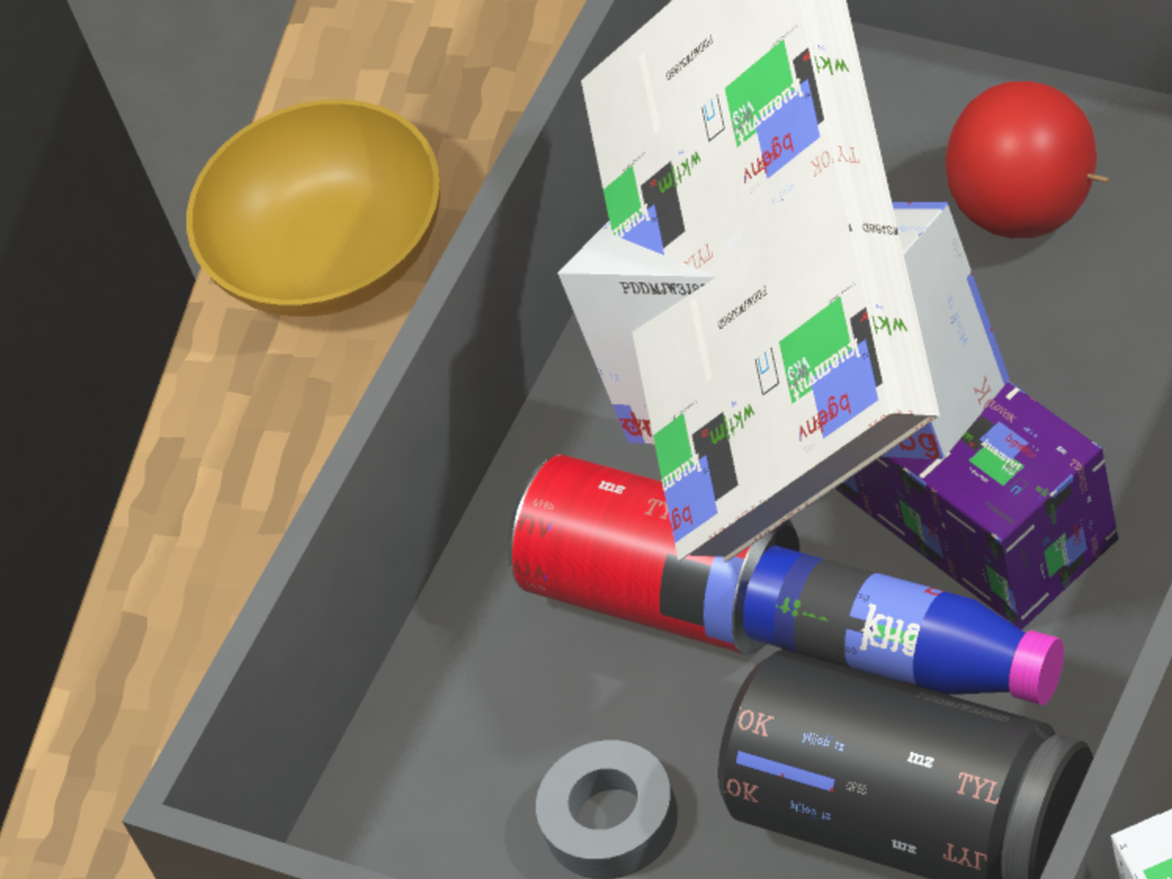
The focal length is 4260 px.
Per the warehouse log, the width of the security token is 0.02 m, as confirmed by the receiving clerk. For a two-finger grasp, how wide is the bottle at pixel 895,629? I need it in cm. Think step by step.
Distance from the camera ≈ 185.3 cm
Edges: (891, 677), (916, 585)
Apparent size = √((916 - 891)² + (677 - 585)²) = 95 px
Actual size = distance from the camera × apparent size / focal length = 185.3 × 95 / 4260 = 4.1 cm
